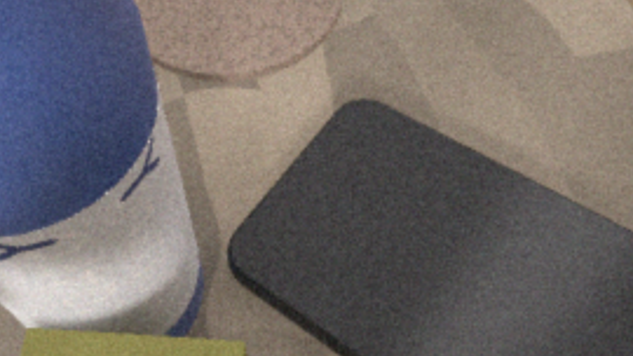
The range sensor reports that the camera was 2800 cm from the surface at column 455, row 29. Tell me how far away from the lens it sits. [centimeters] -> That 2800 cm doesn't fit this picture. I'd estimate 24 cm.
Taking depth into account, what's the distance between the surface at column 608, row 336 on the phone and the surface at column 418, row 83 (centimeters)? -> 9.5 cm
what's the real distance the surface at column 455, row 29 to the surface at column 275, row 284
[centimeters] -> 12.1 cm
